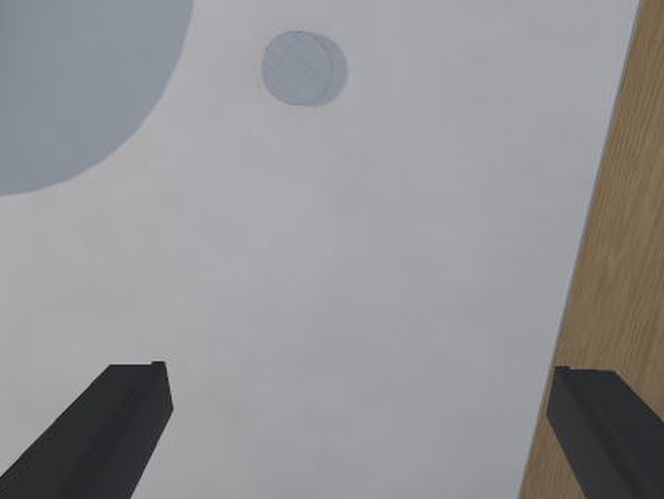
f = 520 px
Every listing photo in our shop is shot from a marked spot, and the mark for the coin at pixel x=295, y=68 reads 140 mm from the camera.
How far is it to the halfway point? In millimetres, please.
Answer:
70 mm.
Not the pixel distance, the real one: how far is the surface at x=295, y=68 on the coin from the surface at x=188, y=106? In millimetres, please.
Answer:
32 mm.
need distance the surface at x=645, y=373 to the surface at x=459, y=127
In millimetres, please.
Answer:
1148 mm.
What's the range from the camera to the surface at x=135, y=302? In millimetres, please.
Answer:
172 mm.
